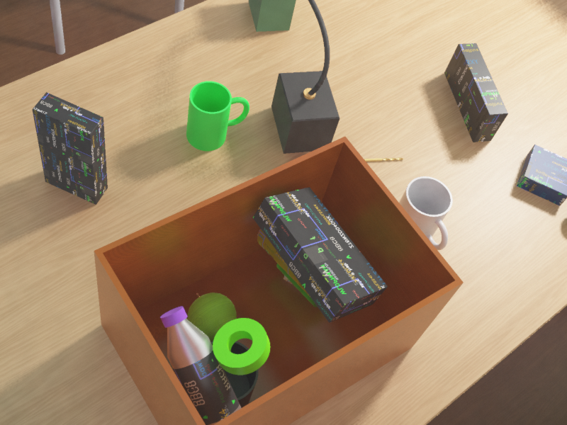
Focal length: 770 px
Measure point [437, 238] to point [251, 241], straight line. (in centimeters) about 32.5 cm
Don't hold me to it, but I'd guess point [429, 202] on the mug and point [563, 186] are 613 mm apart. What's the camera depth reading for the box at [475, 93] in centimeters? about 136.7 cm
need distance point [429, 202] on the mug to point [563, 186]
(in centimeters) about 25.3 cm
